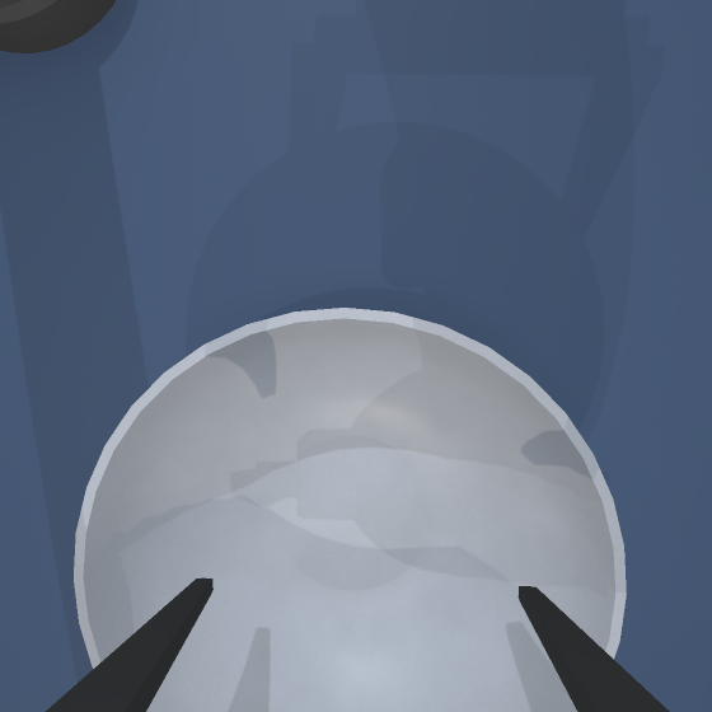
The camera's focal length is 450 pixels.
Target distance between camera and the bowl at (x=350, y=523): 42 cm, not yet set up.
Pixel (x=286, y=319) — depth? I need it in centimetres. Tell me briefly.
13 cm.
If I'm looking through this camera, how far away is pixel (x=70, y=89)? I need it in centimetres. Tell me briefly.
Maybe 18 cm.
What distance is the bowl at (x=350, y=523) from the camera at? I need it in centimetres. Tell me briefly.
Approximately 18 cm.
